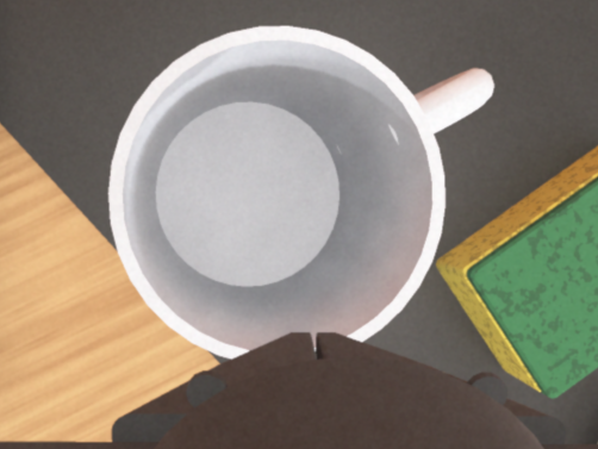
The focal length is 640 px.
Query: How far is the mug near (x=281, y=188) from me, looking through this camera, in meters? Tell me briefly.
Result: The mug near (x=281, y=188) is at a depth of 0.252 m.
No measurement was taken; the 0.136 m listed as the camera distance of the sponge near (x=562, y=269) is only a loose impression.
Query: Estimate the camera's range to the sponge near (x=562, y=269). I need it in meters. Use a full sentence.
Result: Along the camera's viewing axis, the sponge near (x=562, y=269) is 0.235 m out.
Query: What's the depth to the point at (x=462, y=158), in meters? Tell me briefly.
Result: The depth of the point at (x=462, y=158) is 0.266 m.
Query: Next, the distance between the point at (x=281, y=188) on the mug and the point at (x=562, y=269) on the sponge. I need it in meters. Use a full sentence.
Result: Measured in 3D, the distance from the point at (x=281, y=188) on the mug to the point at (x=562, y=269) on the sponge is 0.107 m.
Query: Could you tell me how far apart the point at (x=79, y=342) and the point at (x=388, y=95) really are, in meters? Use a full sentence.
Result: In the real scene, the point at (x=79, y=342) and the point at (x=388, y=95) are separated by 0.164 m, point to point.
